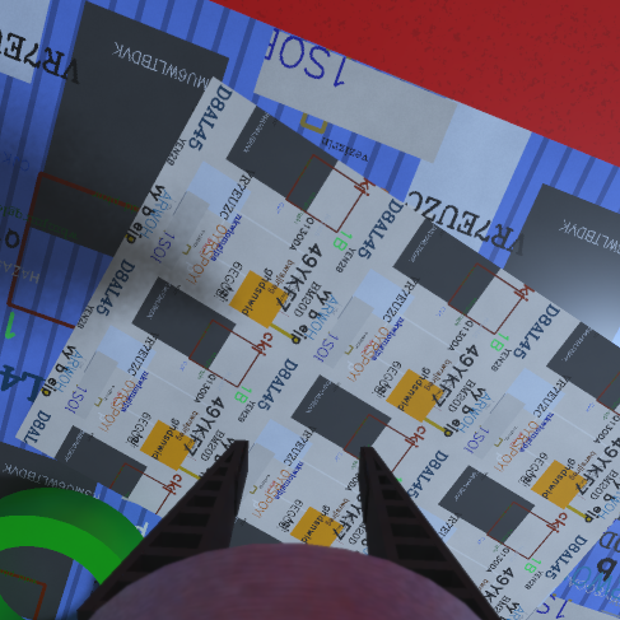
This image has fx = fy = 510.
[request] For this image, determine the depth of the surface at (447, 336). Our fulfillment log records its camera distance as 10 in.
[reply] 10 in
